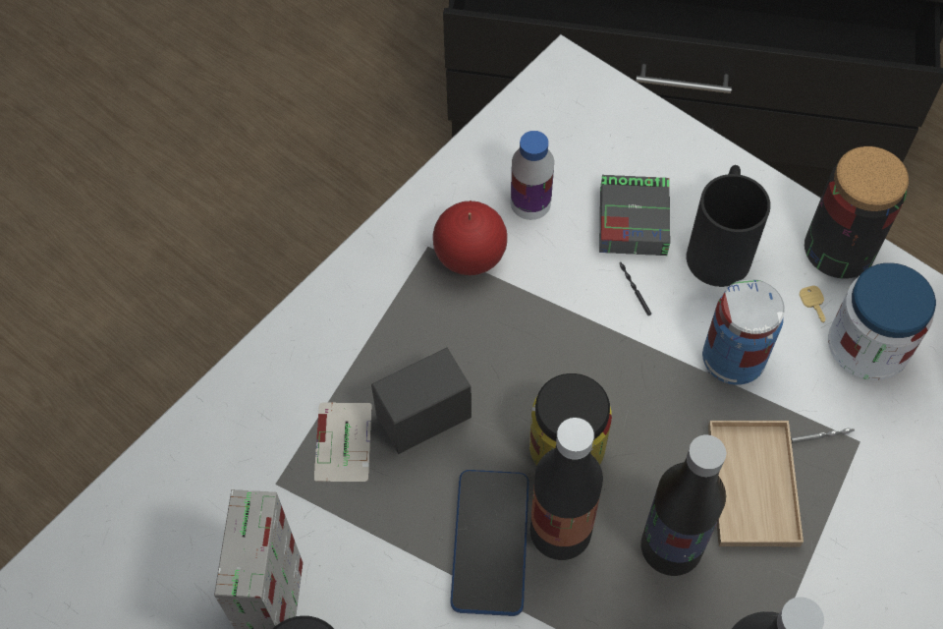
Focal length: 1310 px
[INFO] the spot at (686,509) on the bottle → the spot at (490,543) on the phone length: 8.8 inches
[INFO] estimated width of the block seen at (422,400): 3.7 inches
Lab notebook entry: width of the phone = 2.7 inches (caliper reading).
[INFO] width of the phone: 2.7 inches
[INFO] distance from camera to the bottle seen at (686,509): 44.5 inches
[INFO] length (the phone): 5.6 inches
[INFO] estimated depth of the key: 55.4 inches
